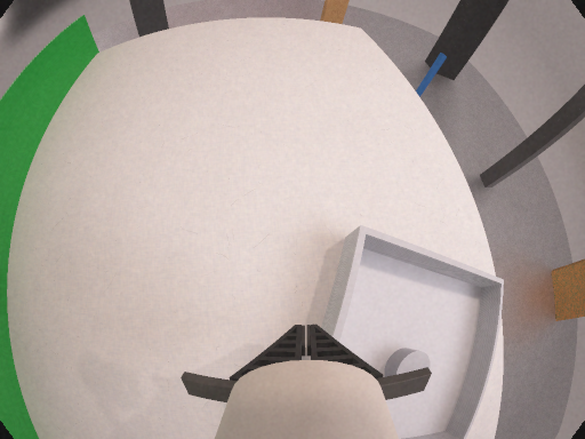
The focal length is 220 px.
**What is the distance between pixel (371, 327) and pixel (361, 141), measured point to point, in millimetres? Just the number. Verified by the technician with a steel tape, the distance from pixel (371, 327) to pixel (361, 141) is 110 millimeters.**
110

